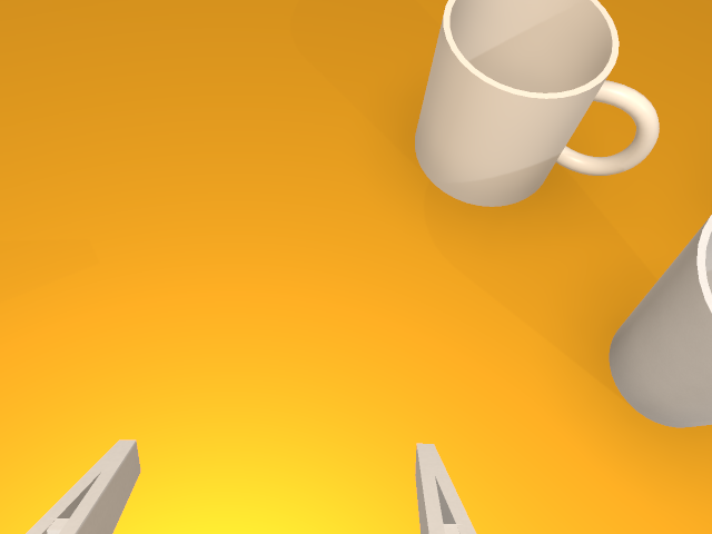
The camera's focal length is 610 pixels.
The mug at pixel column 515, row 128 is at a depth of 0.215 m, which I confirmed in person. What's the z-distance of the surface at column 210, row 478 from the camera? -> It's 0.208 m away.
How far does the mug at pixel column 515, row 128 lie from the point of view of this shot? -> The depth is 0.215 m.
